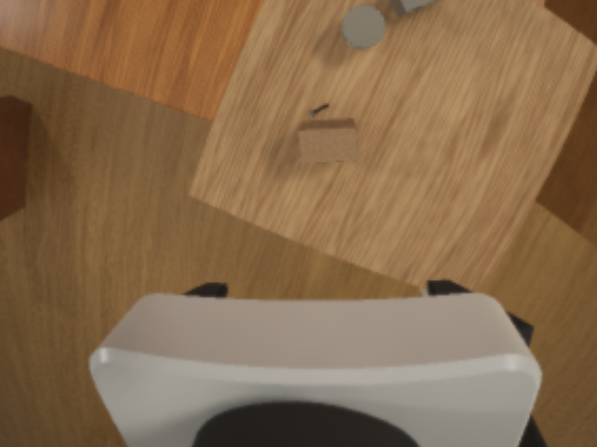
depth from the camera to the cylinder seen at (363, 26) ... 35.5 centimetres
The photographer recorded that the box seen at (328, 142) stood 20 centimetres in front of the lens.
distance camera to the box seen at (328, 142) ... 20 centimetres
